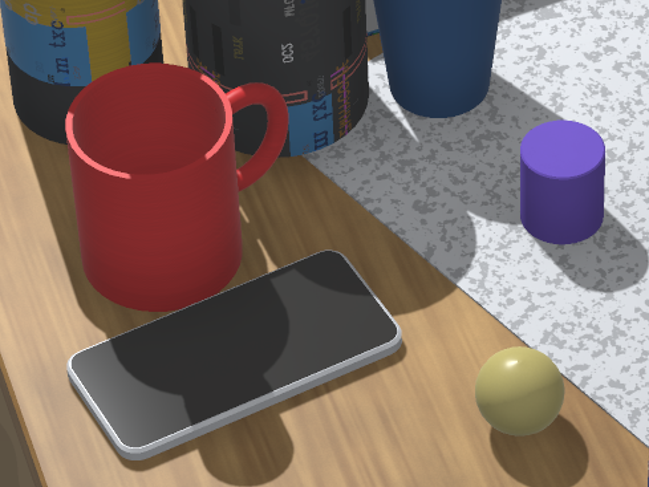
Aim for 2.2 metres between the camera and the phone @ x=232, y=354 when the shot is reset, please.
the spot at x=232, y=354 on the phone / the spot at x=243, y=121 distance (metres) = 0.13
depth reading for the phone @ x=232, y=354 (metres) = 1.69
